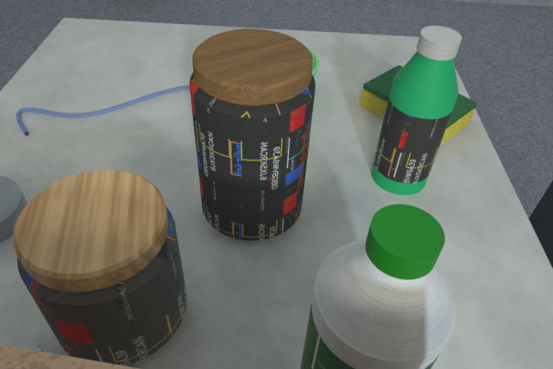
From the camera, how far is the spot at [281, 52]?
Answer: Estimated at 30.7 cm.
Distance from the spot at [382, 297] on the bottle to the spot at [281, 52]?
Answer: I get 18.2 cm.
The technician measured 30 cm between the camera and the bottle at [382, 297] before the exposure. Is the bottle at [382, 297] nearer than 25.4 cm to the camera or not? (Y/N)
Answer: N
